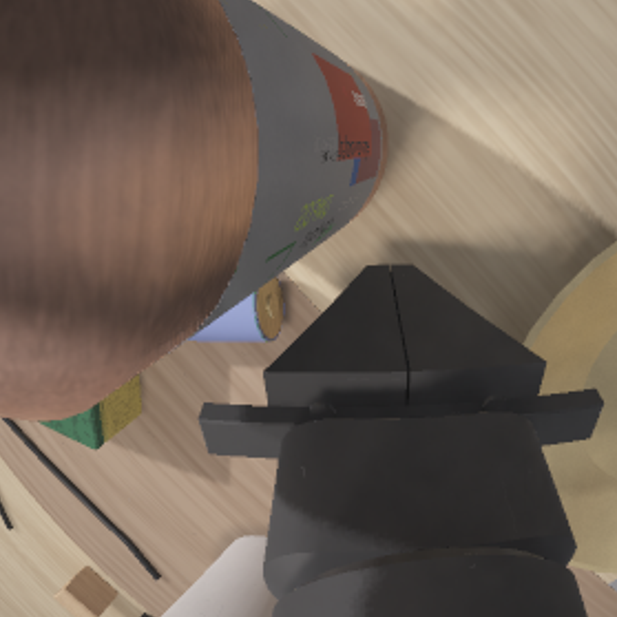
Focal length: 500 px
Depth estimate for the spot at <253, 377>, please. Roughly 20.5 cm.
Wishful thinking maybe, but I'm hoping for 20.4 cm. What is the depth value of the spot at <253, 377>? I'd estimate 20.5 cm.
